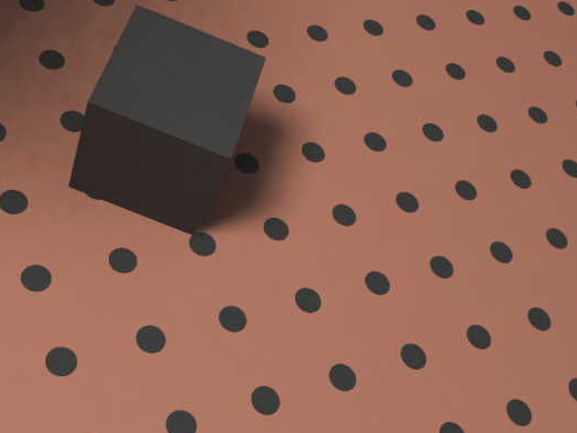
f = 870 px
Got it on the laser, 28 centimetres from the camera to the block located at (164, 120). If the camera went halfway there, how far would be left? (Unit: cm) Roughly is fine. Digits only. 14
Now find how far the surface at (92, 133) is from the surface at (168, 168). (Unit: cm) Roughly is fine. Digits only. 3
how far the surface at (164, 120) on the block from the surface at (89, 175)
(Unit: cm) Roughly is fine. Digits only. 4
